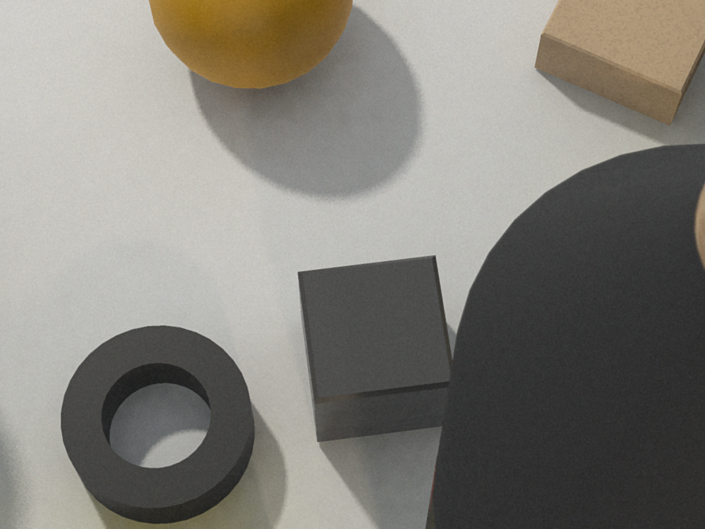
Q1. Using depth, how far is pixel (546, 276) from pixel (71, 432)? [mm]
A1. 265 mm

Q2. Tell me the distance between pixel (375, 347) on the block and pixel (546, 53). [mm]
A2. 127 mm

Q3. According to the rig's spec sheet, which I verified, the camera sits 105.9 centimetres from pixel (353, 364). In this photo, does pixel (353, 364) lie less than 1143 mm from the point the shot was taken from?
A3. yes

